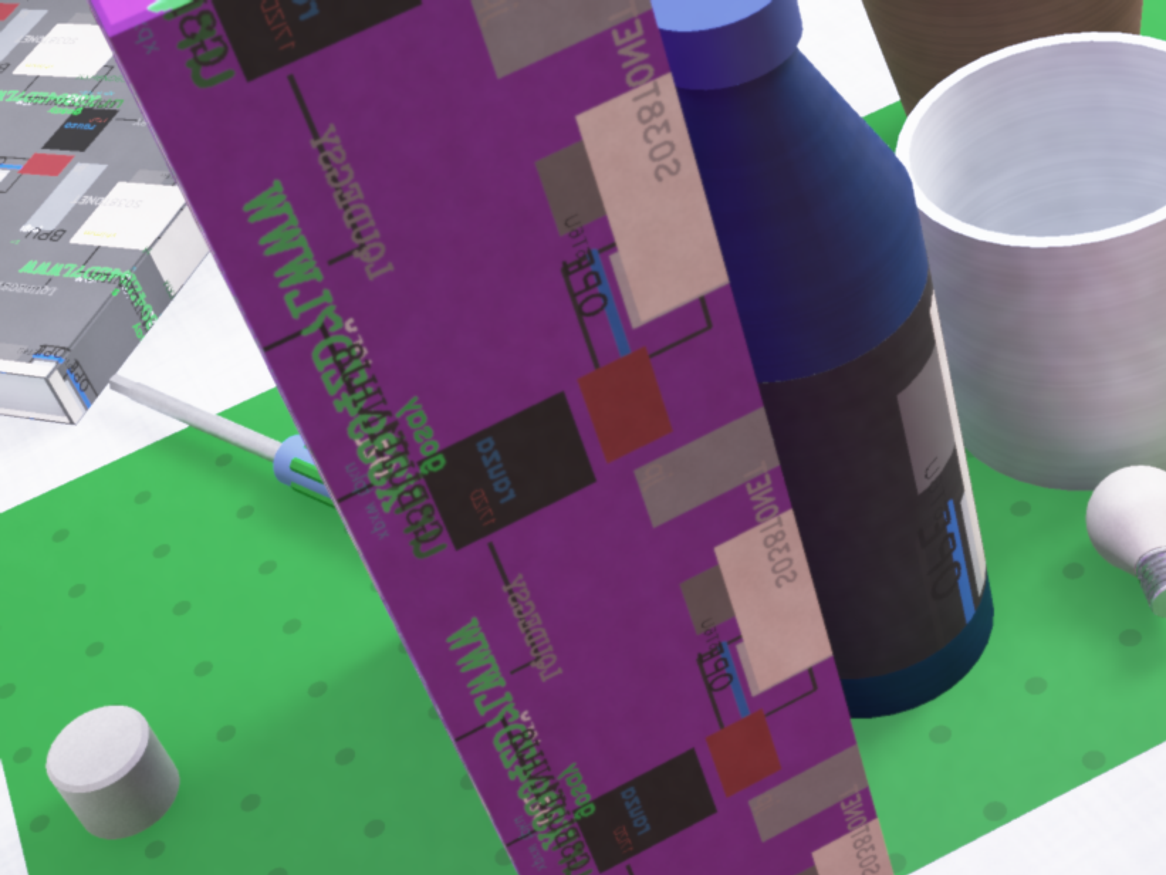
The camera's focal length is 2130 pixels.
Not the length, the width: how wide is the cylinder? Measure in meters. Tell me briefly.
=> 0.026 m or so.
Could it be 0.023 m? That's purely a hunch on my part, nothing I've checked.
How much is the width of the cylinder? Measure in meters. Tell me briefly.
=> Around 0.026 m across.
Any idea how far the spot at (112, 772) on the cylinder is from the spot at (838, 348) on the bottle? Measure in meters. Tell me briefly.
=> Somewhere around 0.213 m.
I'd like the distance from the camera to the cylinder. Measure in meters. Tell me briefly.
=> 0.508 m from the camera.
